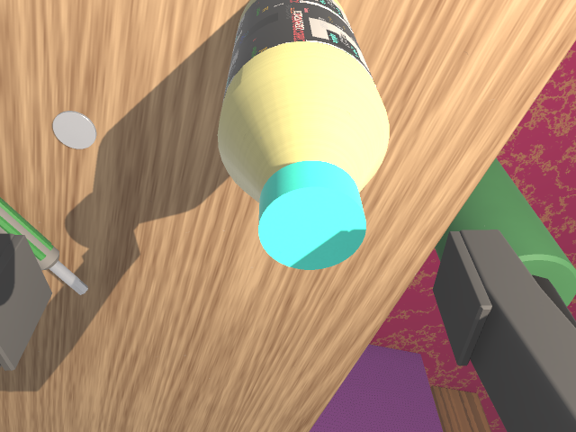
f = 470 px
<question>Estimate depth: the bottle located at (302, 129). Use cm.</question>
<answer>14.1</answer>
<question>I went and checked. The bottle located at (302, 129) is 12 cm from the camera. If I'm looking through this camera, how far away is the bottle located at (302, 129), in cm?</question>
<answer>12</answer>
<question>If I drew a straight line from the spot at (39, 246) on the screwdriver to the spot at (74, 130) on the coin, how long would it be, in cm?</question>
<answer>8</answer>
